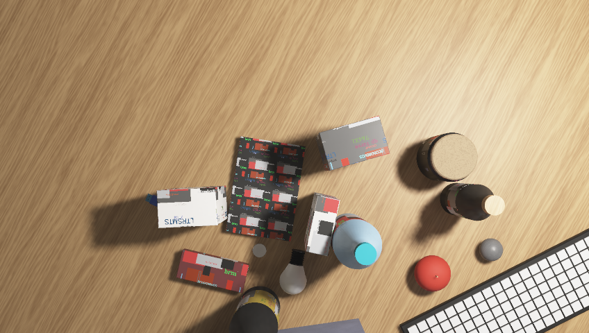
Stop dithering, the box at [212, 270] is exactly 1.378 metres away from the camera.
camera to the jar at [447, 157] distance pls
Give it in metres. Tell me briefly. 1.264 metres.
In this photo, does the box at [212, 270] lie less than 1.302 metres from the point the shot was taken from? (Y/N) N.
